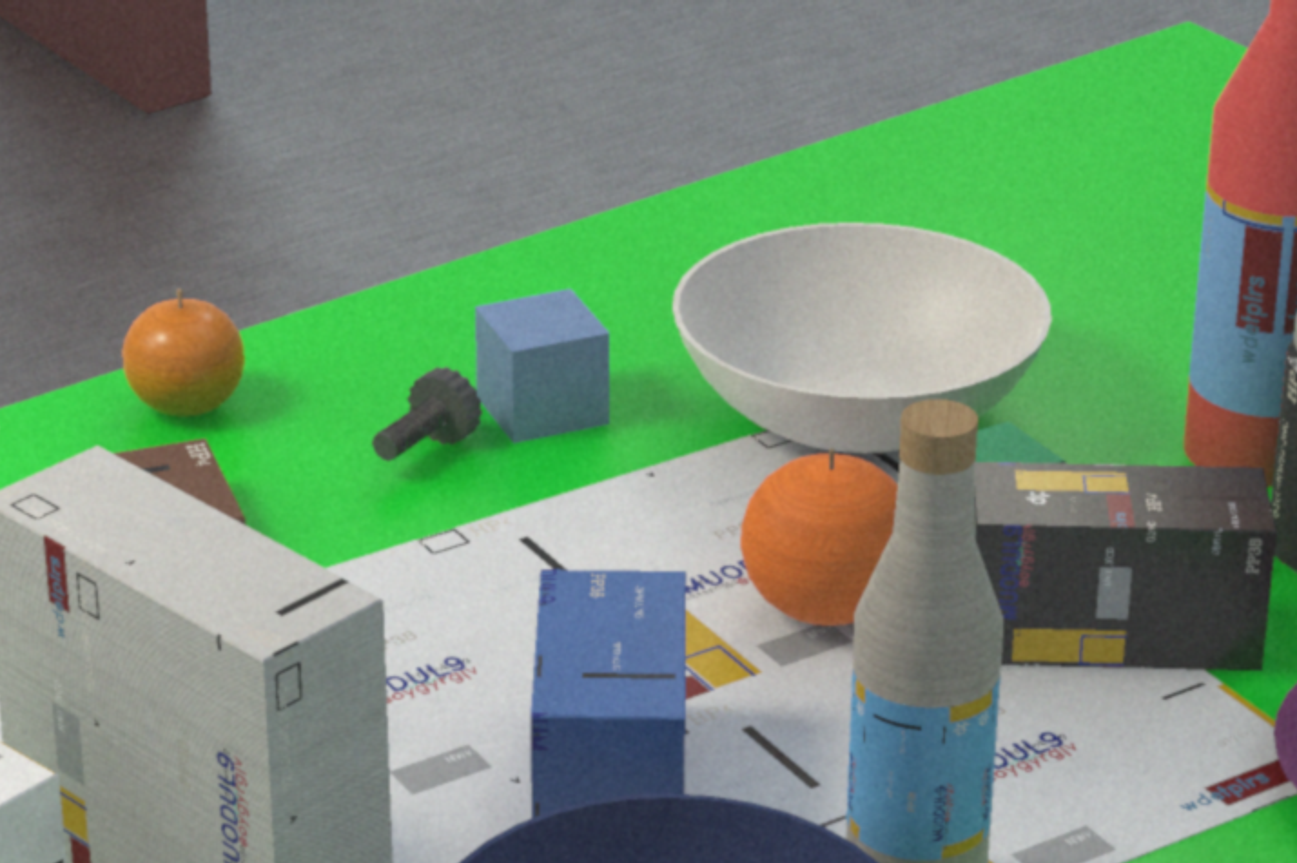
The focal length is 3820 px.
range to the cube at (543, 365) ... 1.93m
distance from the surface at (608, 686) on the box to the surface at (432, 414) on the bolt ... 0.34m
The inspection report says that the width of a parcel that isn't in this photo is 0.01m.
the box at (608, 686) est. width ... 0.06m
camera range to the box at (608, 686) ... 1.62m
